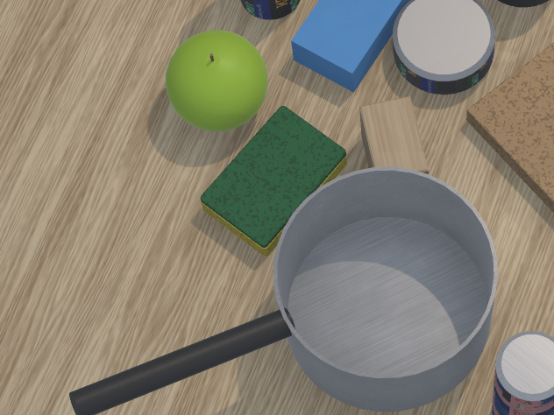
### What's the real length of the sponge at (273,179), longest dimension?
approx. 0.11 metres

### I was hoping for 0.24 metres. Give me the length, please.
approx. 0.11 metres

